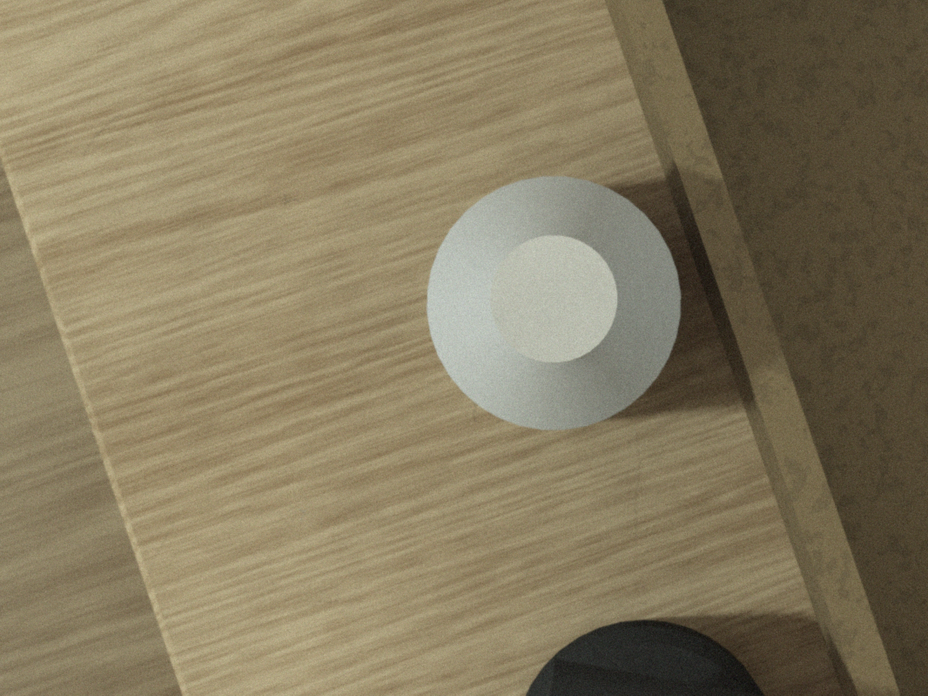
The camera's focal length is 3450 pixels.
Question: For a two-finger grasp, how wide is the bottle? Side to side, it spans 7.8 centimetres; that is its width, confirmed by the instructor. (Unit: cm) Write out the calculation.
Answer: Physical size = 7.8 cm (given)
So the width is 7.8 cm.
